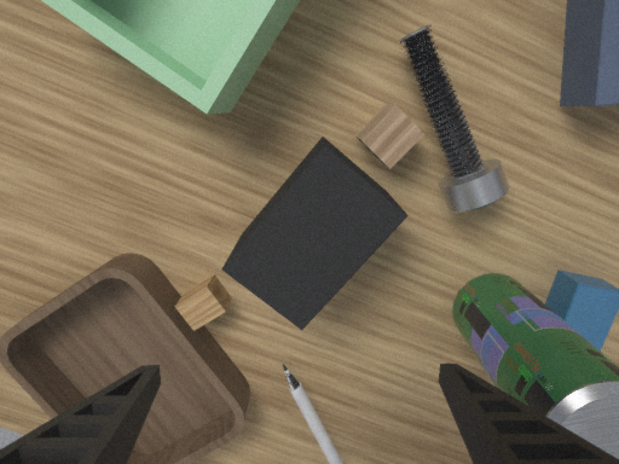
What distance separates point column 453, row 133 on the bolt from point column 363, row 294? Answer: roughly 0.124 meters
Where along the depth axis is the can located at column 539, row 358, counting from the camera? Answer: roughly 0.212 meters
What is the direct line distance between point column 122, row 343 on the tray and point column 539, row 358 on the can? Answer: roughly 0.27 meters
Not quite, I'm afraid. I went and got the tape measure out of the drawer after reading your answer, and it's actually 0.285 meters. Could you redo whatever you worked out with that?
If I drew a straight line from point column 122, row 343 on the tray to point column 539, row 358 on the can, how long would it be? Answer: 0.285 meters
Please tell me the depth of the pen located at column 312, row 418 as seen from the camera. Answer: roughly 0.35 meters
